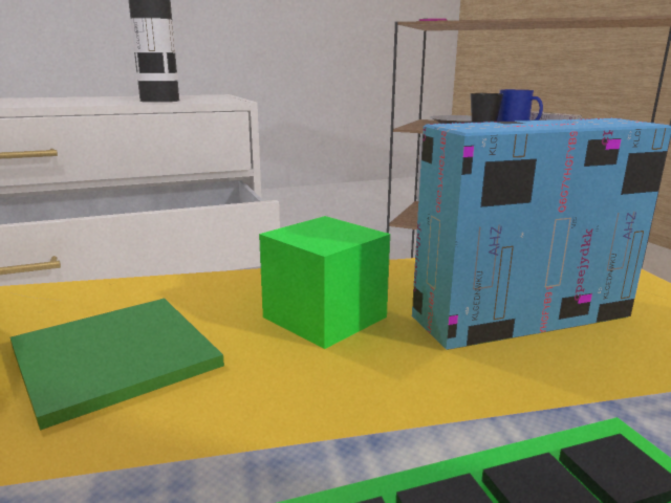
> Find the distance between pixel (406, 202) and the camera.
116.5 inches
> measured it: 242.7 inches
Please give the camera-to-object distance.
242.7 inches
